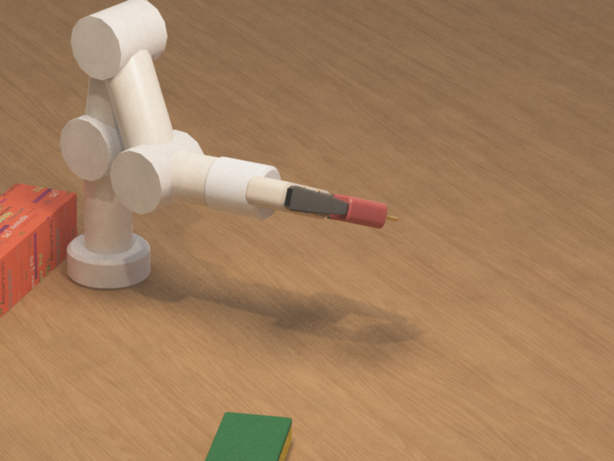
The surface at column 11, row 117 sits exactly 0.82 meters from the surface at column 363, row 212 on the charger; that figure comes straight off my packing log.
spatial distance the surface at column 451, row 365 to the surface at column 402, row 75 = 0.85 meters
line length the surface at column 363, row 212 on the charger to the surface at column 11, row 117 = 0.82 meters
